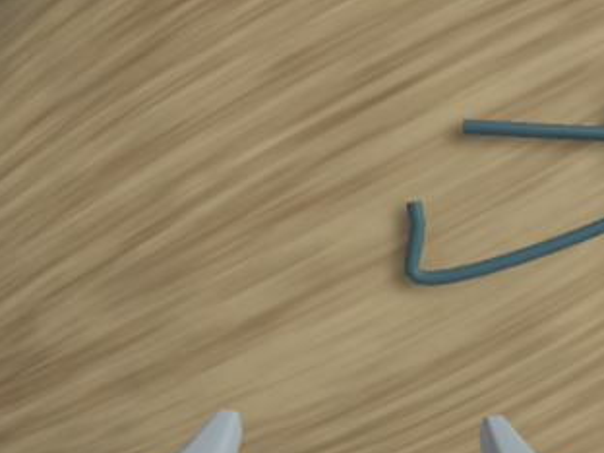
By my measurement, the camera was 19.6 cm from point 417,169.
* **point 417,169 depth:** 19.6 cm.
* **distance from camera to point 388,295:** 20 cm.
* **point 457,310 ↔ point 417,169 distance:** 5.7 cm.
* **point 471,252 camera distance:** 19.3 cm.
